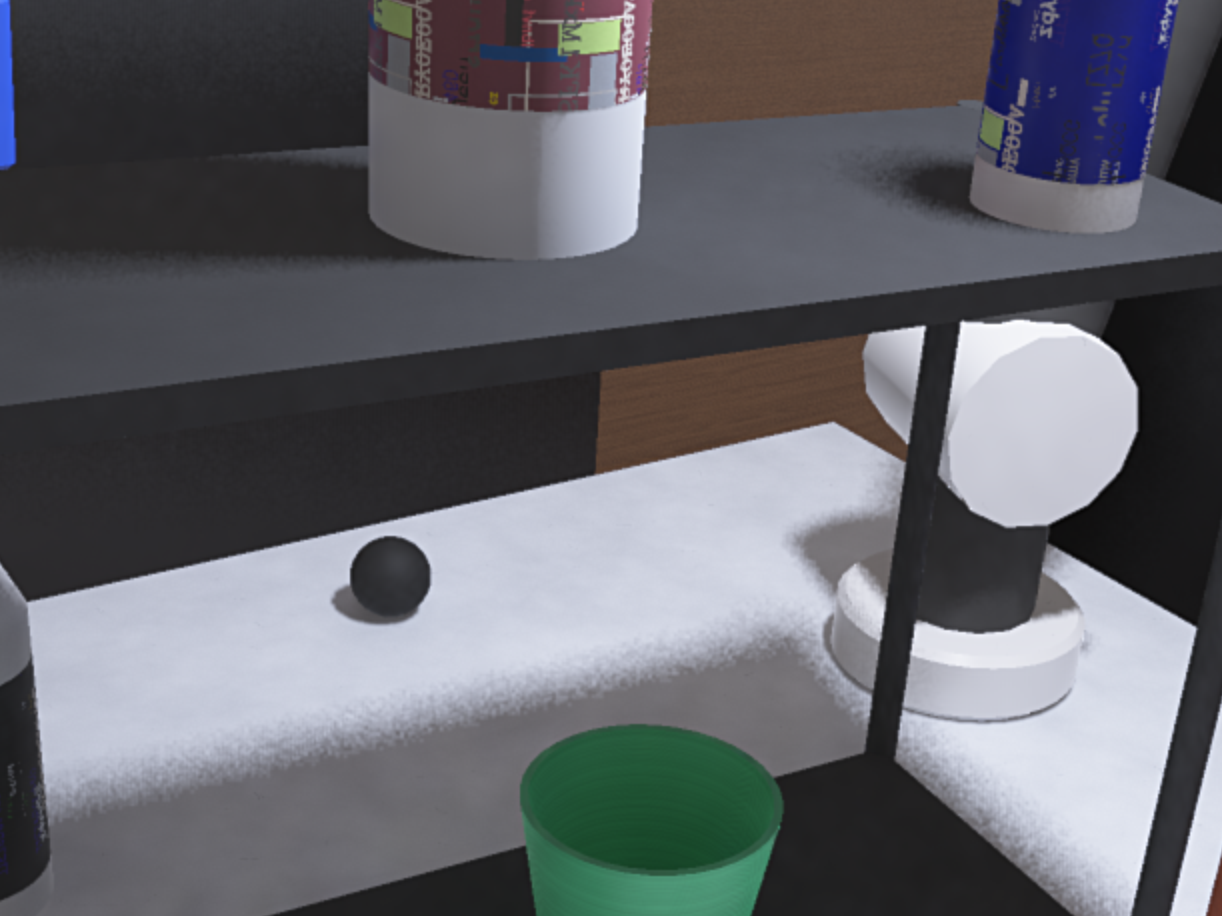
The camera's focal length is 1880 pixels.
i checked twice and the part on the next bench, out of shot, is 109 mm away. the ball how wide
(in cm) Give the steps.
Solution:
Depth: about 91.5 cm
Edges: (362, 548), (419, 605)
Size in pixels = sqrt((419 - 362)^2 + (605 - 548)^2) = 81 px
Actual size = depth * size in pixels / focal length = 91.5 * 81 / 1880 = 3.9 cm
